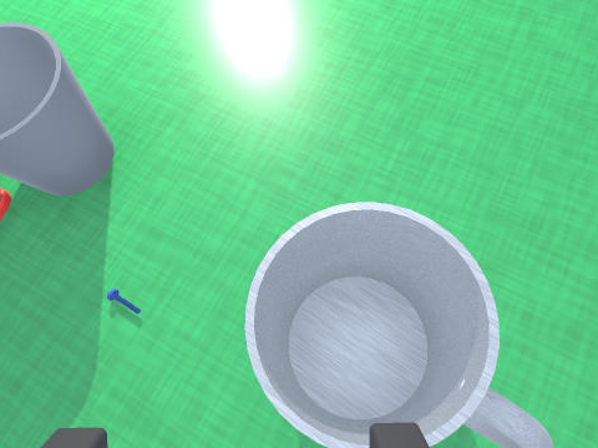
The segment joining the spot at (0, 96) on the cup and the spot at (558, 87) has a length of 36.2 centimetres.
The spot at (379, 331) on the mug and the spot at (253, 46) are 22.7 centimetres apart.
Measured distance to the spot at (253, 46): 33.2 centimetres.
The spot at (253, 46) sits 33.2 centimetres from the camera.
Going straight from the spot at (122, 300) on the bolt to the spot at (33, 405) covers 7.8 centimetres.
